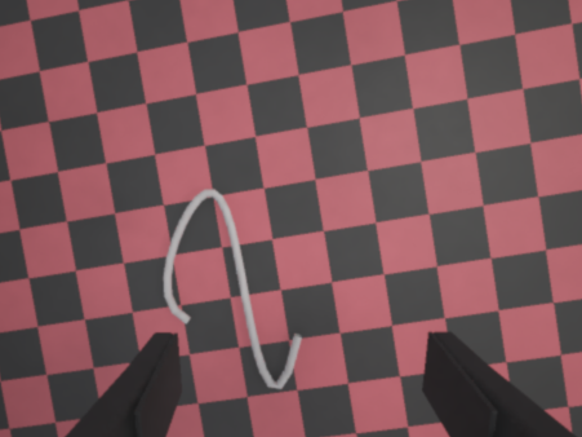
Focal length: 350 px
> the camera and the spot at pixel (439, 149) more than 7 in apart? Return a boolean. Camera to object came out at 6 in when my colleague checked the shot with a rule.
False.
